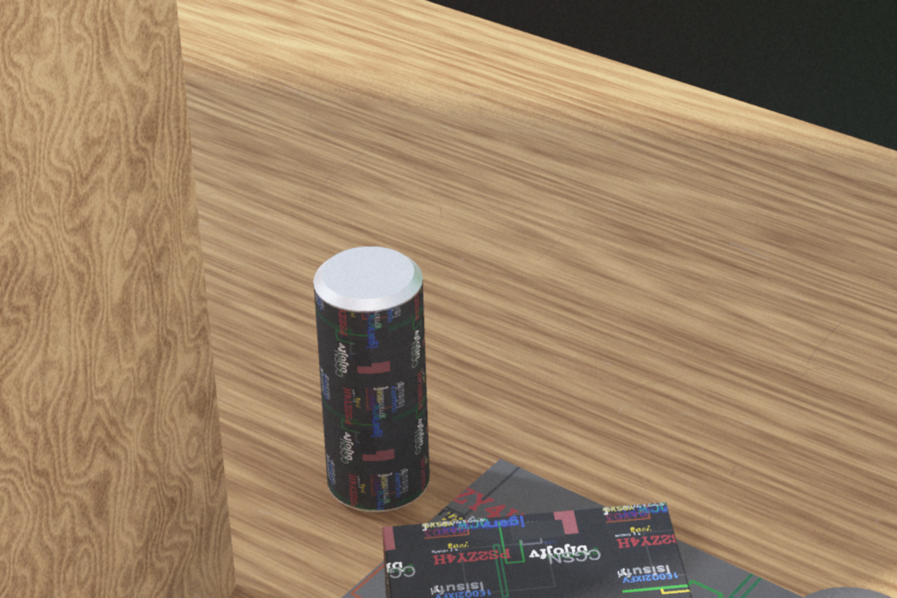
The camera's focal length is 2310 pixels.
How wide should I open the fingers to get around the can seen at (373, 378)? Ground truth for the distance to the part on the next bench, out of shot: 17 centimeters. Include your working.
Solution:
Distance ≈ 114.3 cm
Edge pixels: (321, 383), (425, 375)
Size in the image = √((425 - 321)² + (383 - 375)²) = 104 px
Actual size = distance × size in the image / focal length = 114.3 × 104 / 2310 = 5.1 cm
